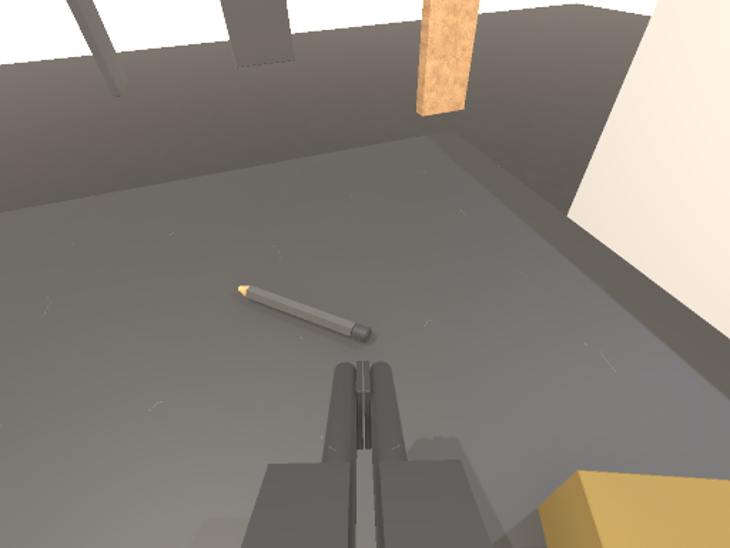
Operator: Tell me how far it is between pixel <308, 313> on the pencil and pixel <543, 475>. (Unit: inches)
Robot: approx 5.9 inches
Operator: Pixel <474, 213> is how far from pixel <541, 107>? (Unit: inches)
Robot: Roughly 87.6 inches in a straight line.
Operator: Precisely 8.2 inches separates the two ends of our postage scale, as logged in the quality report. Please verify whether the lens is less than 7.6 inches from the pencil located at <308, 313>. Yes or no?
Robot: no
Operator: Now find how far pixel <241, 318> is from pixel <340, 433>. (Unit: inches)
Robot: It comes to 6.6 inches.
